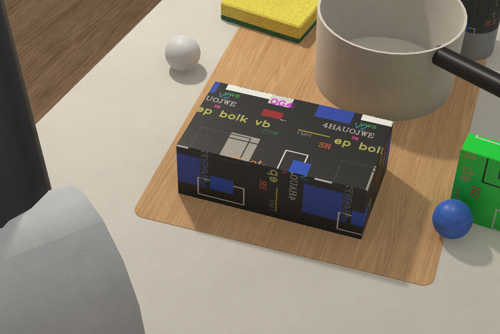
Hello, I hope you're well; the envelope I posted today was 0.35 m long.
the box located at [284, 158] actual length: 0.209 m
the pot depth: 1.087 m
